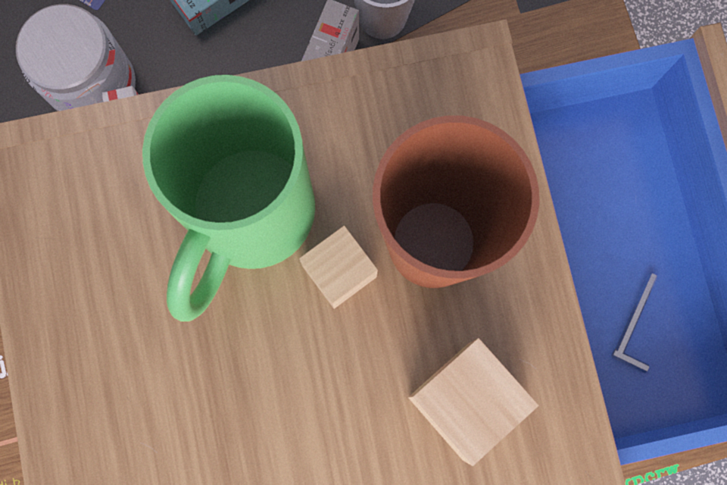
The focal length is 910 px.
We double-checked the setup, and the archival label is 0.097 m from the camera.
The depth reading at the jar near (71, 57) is 0.781 m.
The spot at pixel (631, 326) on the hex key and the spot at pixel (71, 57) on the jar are 0.516 m apart.
